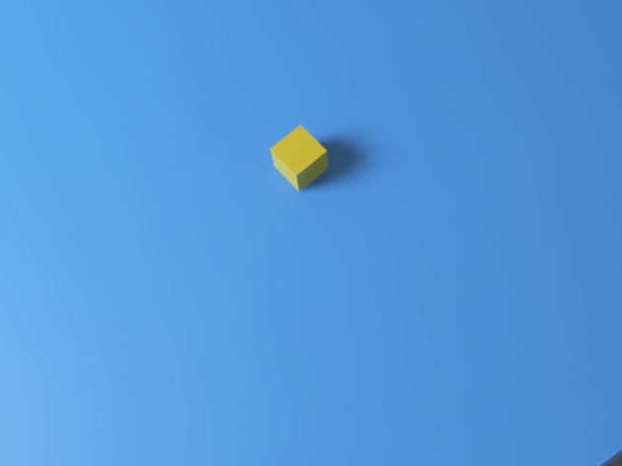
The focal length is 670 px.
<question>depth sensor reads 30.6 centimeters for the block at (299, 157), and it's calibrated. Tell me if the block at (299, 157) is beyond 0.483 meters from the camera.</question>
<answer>No.</answer>
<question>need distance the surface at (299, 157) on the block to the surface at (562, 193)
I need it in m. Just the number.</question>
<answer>0.124</answer>
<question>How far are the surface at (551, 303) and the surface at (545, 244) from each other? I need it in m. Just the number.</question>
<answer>0.028</answer>
